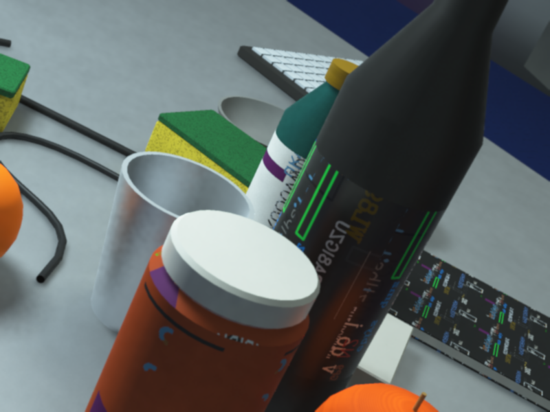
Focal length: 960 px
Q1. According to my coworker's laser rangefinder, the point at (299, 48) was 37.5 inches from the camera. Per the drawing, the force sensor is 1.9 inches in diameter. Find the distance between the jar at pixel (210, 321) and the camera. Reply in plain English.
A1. Depth: 11.7 inches.

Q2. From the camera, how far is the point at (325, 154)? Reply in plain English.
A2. It's 14.4 inches away.

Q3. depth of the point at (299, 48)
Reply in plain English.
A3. From what you told me, 37.5 inches.

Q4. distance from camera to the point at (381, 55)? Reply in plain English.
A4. The camera is 14.1 inches from the point at (381, 55).

